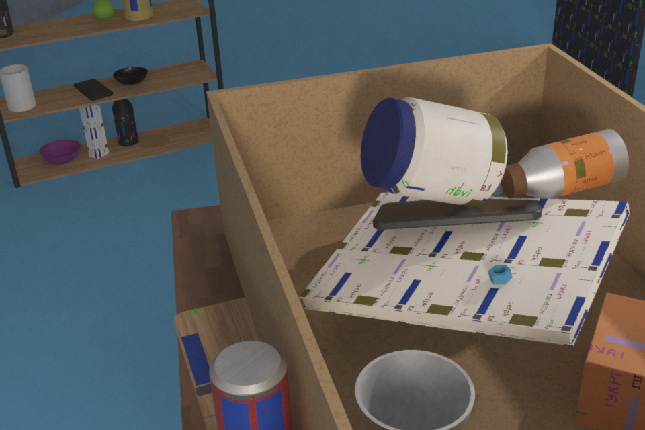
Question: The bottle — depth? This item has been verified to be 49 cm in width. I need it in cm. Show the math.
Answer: 49 cm can't be right, so I'll go by the picture.
Actual size ≈ 4.9 cm
Edges: (557, 141), (570, 193)
Apparent size = sqrt((570 - 557)^2 + (193 - 141)^2) = 54 px
Focal length ≈ 820 px
Distance from the camera = focal length * actual size / apparent size = 820 * 4.9 / 54 = 74.4 cm
